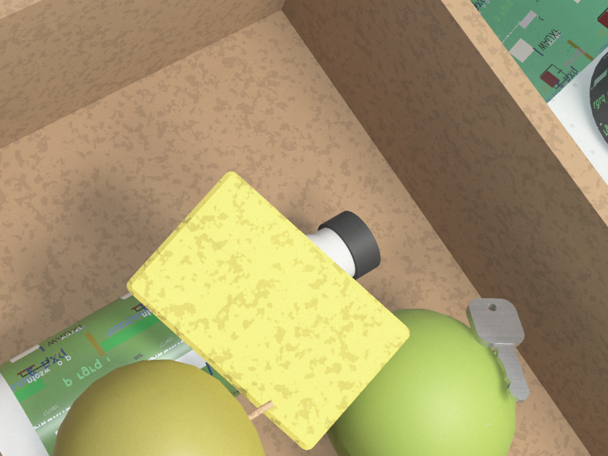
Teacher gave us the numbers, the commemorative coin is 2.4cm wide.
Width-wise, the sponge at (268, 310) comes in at 6cm.
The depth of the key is 41.1cm.
